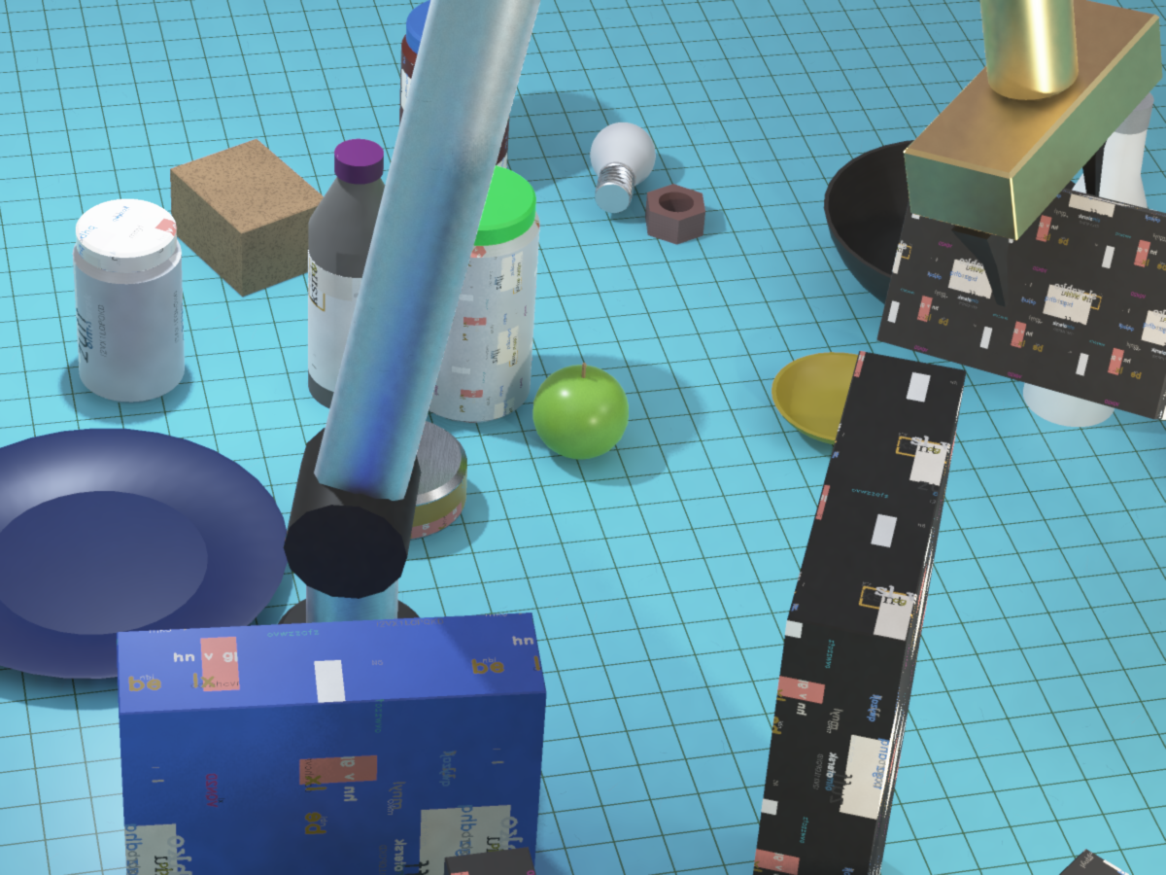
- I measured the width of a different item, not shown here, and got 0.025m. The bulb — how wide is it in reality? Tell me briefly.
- Somewhere near 0.04m.
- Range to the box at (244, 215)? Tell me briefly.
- Roughly 2.03m from the viewpoint.
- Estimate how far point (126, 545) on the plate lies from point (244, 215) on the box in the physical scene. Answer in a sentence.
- It's about 0.29m.
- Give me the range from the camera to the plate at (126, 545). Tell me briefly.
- Around 1.84m.
